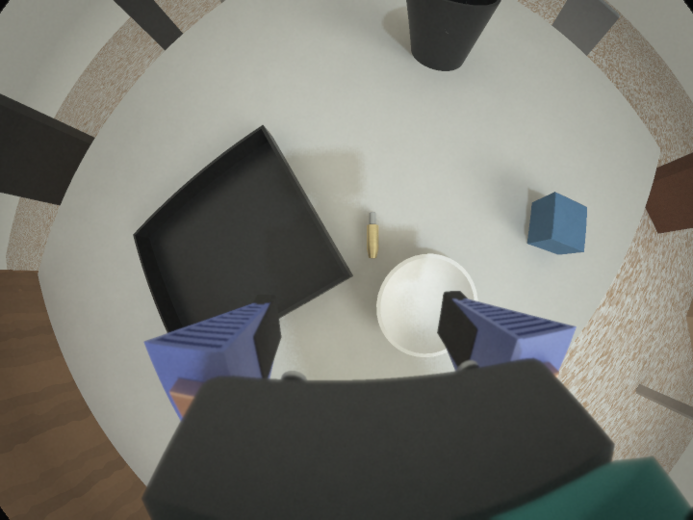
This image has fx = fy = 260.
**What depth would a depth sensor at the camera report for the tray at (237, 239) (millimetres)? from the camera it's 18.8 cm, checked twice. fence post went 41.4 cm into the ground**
188 mm

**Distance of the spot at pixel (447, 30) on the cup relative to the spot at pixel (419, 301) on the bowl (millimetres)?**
193 mm

